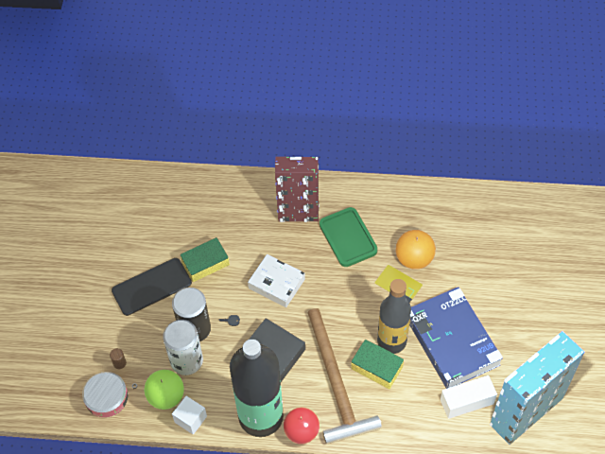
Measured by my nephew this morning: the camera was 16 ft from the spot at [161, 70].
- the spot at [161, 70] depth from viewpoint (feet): 16
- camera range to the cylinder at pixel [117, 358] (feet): 9.4
